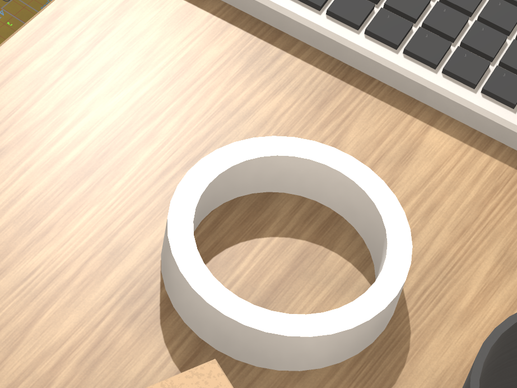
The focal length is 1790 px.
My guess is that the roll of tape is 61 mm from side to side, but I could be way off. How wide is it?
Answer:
About 94 mm.
